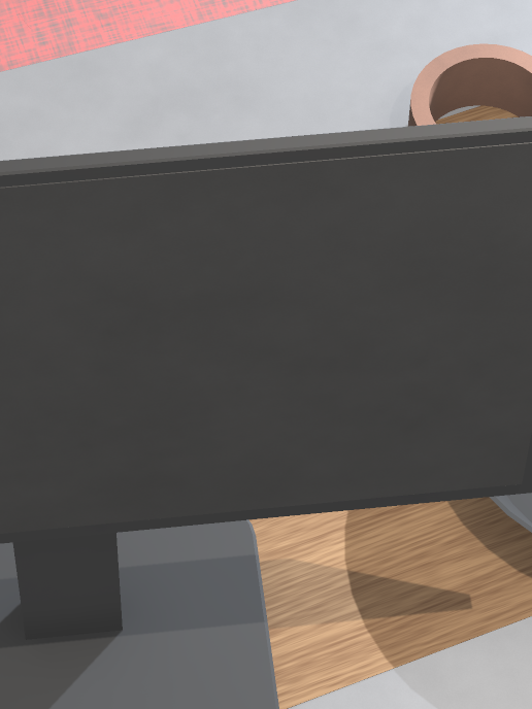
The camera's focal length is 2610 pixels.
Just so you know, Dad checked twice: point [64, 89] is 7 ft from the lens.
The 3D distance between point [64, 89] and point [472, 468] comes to 2 ft.
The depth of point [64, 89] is 7 ft.
